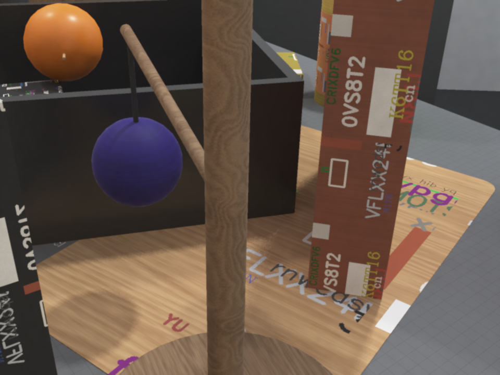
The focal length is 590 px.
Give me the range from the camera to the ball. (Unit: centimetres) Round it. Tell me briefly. It's about 34 cm away.
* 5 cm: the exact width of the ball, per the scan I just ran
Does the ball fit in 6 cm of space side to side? Yes.
